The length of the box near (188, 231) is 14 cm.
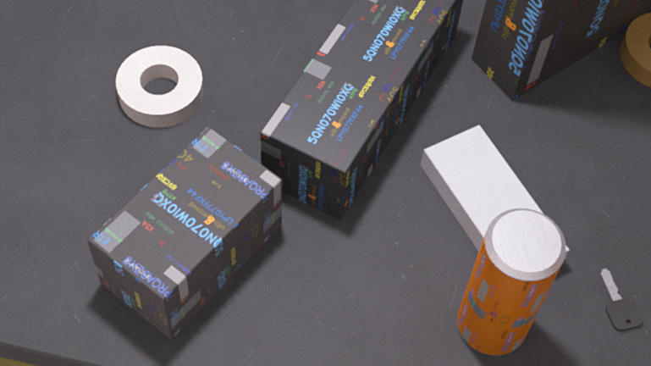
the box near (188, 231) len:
14 cm.
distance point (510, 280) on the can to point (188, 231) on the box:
22.6 cm.
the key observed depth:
81.8 cm.
